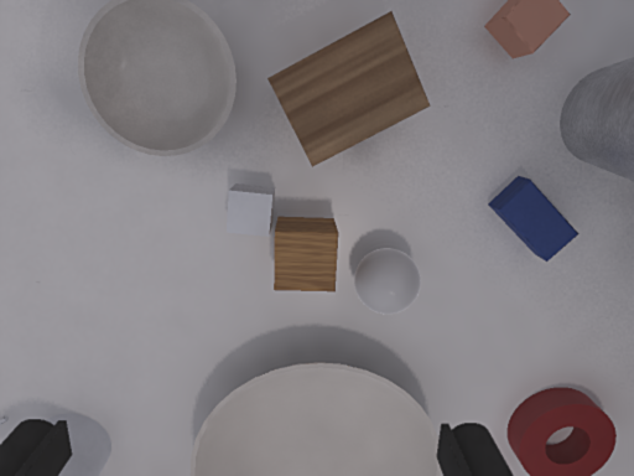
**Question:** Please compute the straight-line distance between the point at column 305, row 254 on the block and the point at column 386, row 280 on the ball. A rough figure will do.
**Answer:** My estimate is 5 centimeters.

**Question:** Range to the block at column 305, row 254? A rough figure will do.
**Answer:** Roughly 24 centimeters from the viewpoint.

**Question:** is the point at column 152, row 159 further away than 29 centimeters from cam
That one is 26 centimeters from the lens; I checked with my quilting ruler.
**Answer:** No.

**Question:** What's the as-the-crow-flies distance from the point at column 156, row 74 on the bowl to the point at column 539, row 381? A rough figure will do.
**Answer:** It comes to 33 centimeters.

